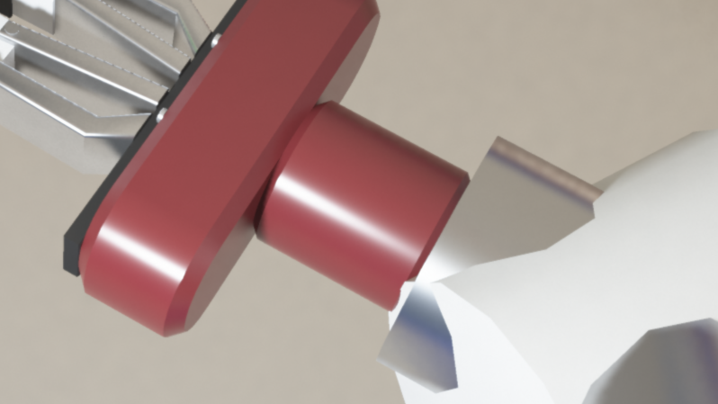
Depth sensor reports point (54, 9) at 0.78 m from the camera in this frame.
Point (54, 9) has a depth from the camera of 0.78 m.
